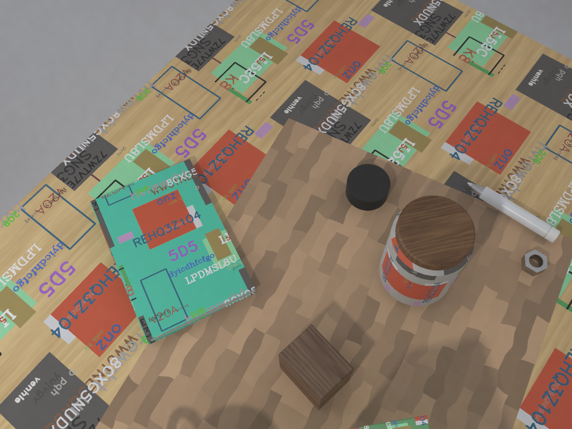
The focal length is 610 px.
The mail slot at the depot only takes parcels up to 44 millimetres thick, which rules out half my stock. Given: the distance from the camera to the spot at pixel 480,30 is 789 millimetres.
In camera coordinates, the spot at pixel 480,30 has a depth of 789 millimetres.
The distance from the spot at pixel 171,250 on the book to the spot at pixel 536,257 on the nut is 388 millimetres.
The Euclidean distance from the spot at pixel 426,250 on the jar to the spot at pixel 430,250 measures 3 millimetres.
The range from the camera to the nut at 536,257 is 645 millimetres.
